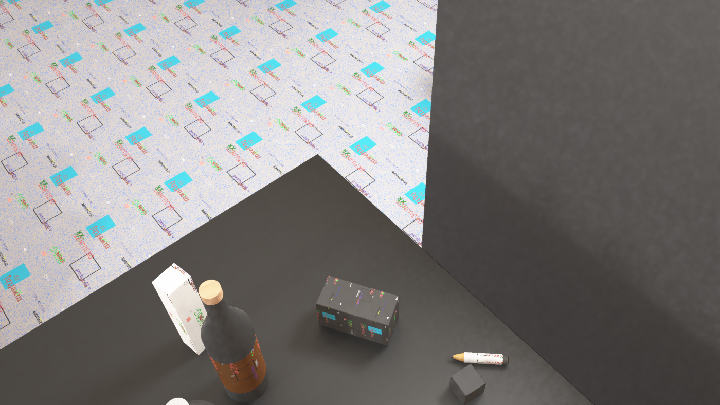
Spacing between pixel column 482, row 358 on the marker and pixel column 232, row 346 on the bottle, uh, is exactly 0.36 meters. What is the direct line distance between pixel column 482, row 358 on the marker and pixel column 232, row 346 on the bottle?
0.36 meters.

